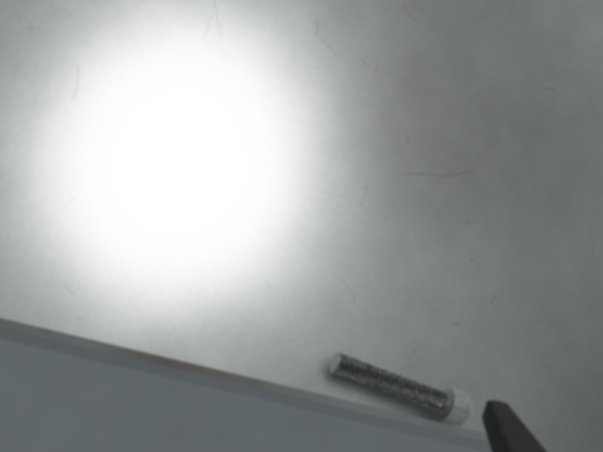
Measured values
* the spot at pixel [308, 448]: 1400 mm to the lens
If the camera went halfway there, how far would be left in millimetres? That would be 700 mm.
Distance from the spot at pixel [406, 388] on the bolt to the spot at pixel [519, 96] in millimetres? I get 144 mm.
